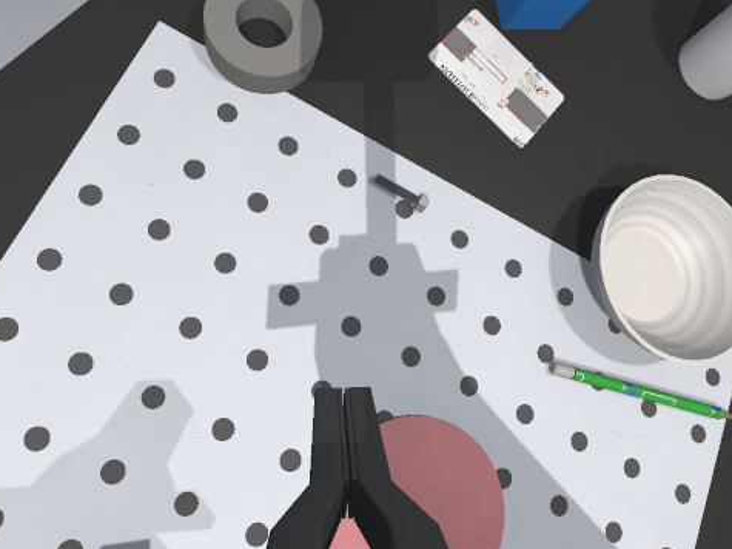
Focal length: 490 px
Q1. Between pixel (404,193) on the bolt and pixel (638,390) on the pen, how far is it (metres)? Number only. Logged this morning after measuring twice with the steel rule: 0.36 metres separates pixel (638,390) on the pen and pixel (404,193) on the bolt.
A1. 0.36

